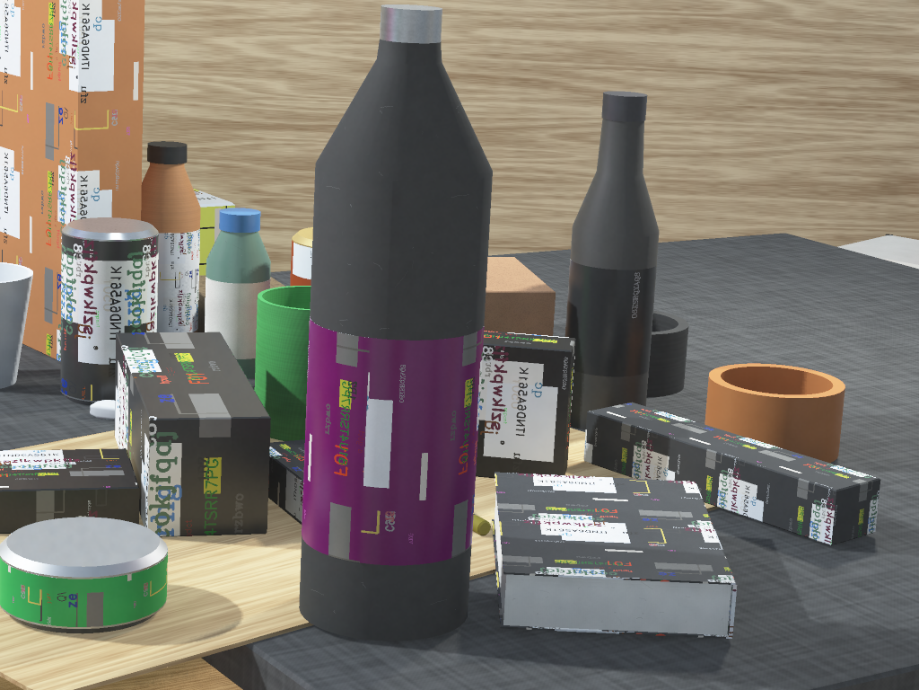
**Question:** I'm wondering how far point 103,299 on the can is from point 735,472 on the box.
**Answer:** Straight line: 45 centimeters.

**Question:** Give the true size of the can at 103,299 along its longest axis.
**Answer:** It comes to about 13 centimeters.

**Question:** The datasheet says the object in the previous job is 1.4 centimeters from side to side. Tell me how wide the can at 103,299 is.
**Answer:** Around 6 centimeters, I'd say.

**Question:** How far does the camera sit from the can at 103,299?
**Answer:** Approximately 144 centimeters.

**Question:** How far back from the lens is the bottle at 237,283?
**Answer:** That's 153 centimeters.

